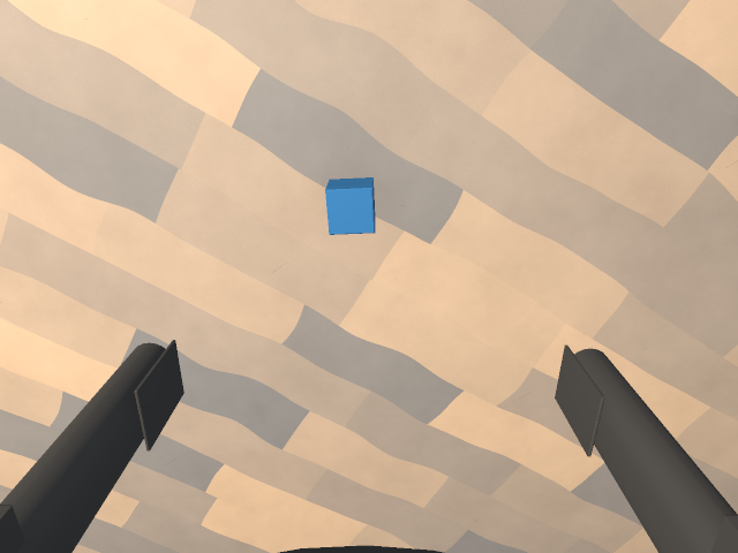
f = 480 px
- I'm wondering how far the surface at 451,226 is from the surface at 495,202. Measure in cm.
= 3.3
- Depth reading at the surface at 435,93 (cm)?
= 30.1
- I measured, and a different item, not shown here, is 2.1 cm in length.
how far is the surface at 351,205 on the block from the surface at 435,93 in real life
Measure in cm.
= 8.7
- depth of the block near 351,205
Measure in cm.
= 30.1
